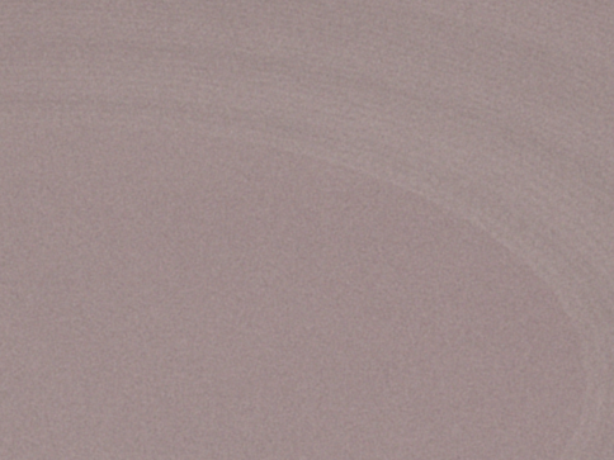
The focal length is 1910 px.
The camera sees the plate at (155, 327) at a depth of 19.8 cm.
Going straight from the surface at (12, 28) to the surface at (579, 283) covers 9 cm.
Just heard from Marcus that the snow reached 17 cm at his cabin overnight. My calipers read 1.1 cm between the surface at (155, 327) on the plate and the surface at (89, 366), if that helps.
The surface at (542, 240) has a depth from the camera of 22 cm.
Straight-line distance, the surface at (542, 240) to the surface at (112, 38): 7.1 cm.
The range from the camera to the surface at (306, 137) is 24.5 cm.
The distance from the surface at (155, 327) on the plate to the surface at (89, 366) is 1.1 cm.
